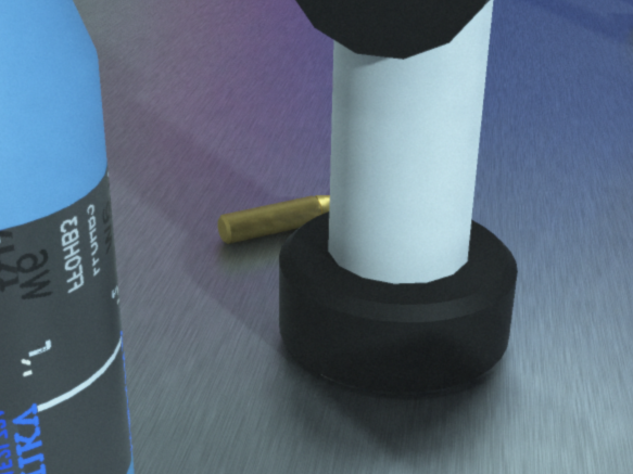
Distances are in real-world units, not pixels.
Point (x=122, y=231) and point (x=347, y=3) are 7.5 inches apart.
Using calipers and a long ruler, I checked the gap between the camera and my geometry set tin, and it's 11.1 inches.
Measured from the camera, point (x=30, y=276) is 7.4 inches away.
